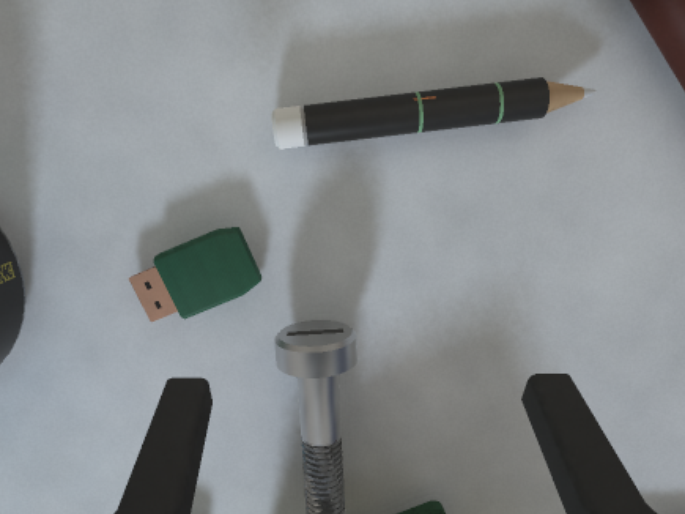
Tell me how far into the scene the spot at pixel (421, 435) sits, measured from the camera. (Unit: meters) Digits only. 0.164
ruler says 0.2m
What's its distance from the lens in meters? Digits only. 0.2
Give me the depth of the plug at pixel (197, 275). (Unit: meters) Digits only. 0.172
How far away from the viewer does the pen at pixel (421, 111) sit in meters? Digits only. 0.162
